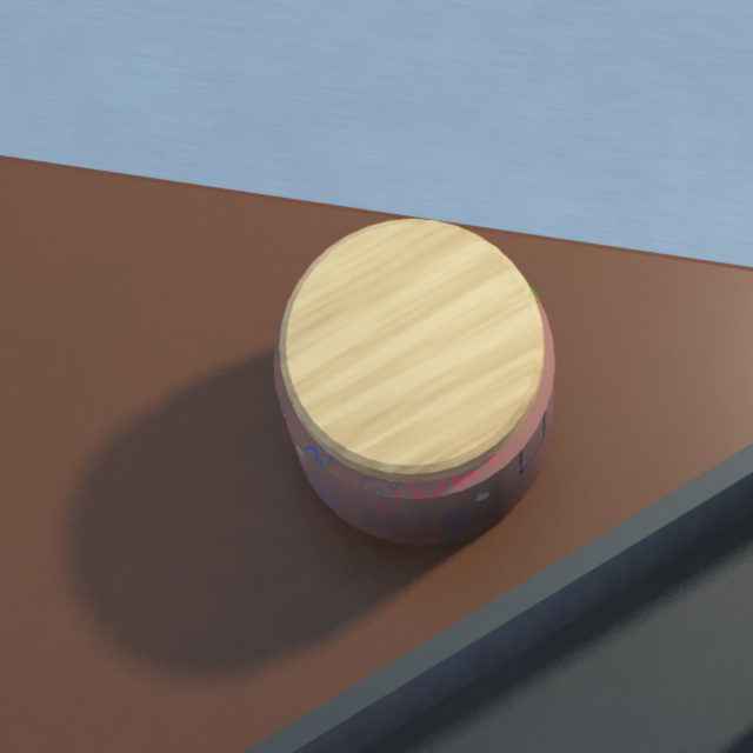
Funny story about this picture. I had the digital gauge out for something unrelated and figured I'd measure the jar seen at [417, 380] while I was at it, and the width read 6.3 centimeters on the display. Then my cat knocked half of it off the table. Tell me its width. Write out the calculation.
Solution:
True span = 6.3 cm (as stated)
Answer: 6.3 cm
